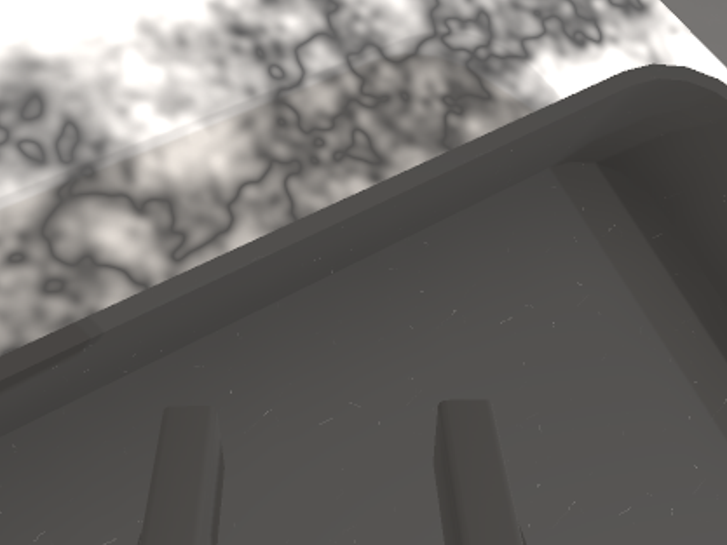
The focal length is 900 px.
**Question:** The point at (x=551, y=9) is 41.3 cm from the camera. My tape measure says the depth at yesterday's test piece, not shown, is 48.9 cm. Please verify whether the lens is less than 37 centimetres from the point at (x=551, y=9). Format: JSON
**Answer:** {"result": false}

